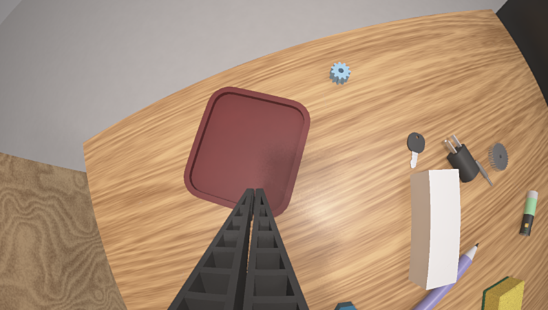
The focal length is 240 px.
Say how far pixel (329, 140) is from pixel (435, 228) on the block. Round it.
15cm
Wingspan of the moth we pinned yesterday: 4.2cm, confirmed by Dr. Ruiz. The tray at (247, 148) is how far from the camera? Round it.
26cm
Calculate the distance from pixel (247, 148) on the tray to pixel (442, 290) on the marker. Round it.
29cm
